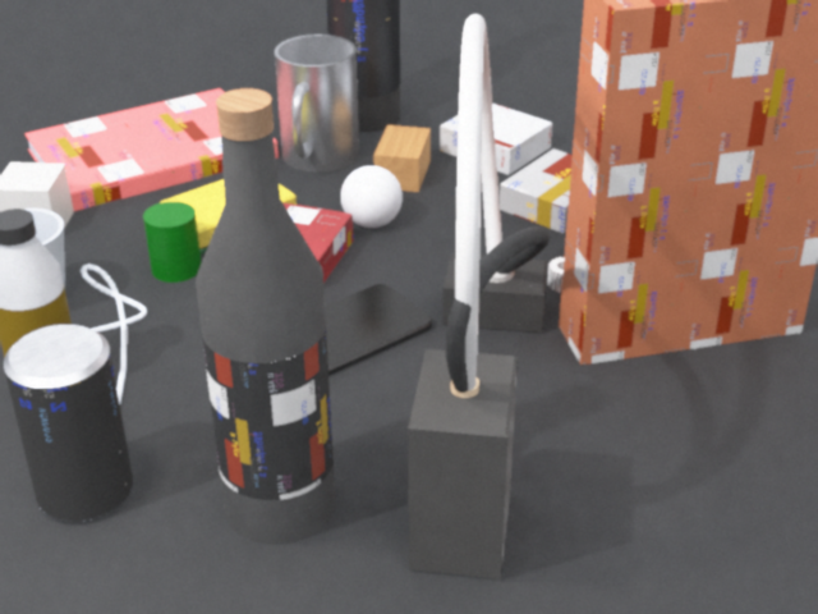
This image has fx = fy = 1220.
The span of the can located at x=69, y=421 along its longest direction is 0.133m.
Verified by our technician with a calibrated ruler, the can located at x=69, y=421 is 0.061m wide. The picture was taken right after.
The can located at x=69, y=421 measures 0.061m across.
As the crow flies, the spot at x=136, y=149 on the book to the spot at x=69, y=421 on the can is 0.499m.
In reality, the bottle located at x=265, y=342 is 0.069m wide.
